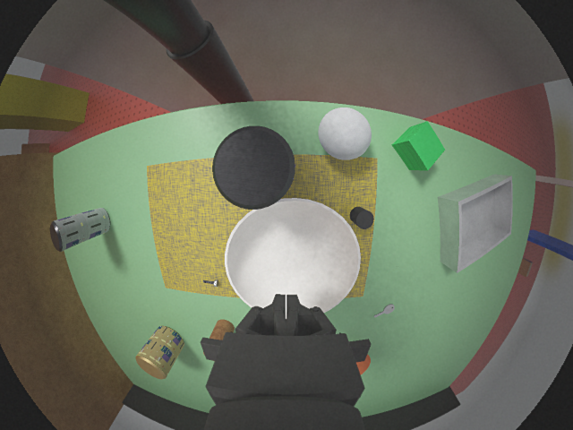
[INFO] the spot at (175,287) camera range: 31 cm
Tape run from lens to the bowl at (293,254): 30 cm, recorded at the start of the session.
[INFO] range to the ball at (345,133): 20 cm
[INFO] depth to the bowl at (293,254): 30 cm
